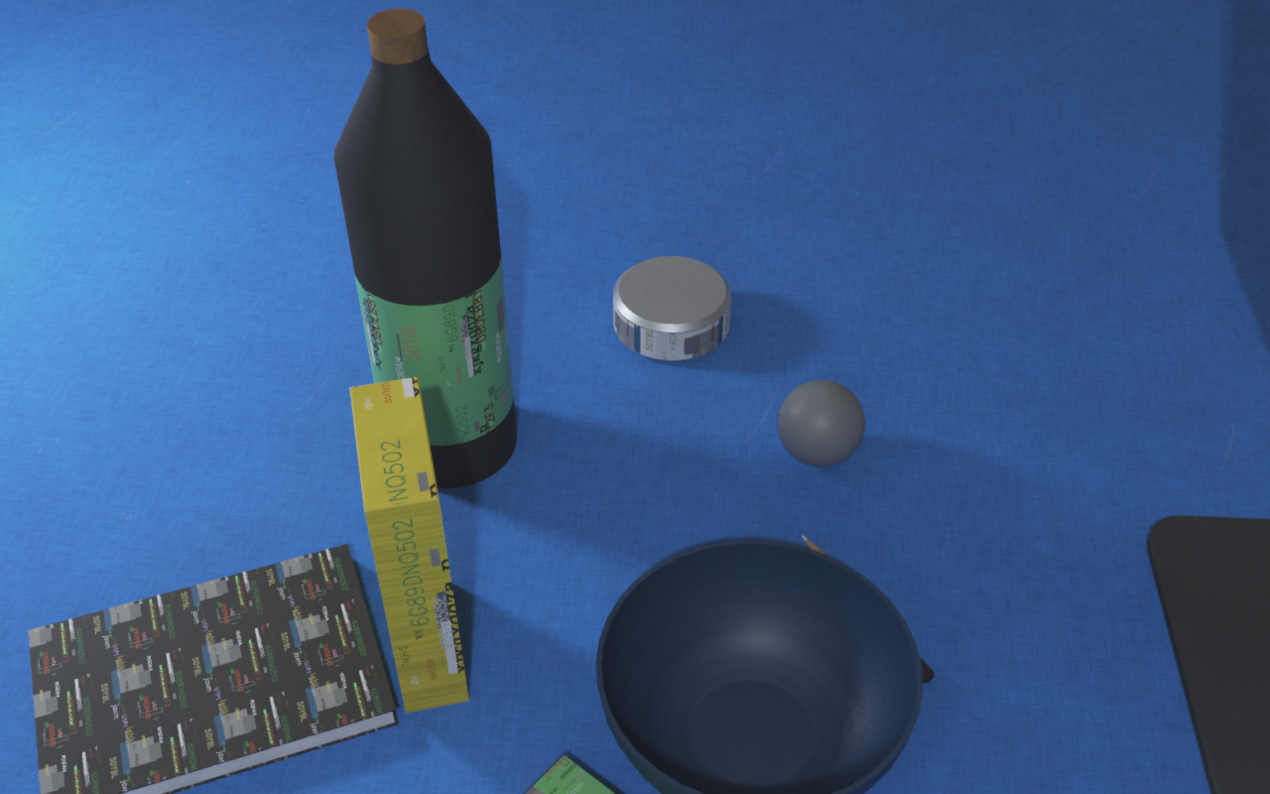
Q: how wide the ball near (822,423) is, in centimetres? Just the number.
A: 5.5
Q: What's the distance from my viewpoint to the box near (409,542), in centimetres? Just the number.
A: 70.1
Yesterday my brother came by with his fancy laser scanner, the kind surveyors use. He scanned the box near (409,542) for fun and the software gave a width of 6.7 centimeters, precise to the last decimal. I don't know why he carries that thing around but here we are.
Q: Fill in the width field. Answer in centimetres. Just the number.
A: 6.7
